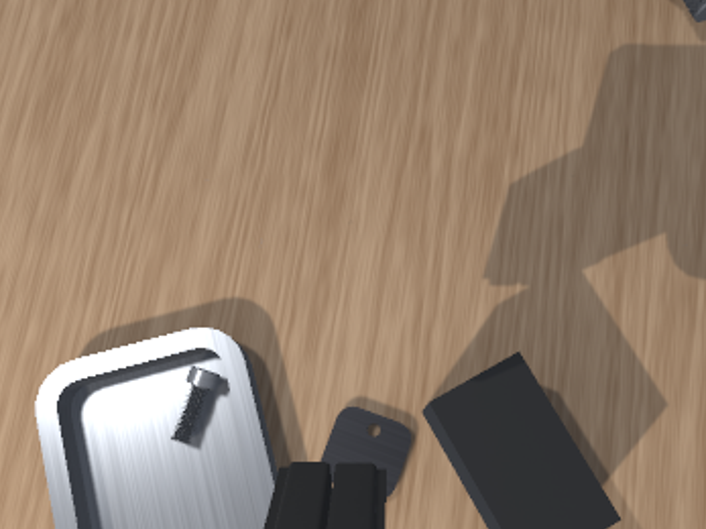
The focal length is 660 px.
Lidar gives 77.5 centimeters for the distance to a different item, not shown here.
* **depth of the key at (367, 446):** 19.5 centimeters.
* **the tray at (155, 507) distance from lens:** 19.4 centimeters.
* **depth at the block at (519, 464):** 16.4 centimeters.
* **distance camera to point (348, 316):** 21.1 centimeters.
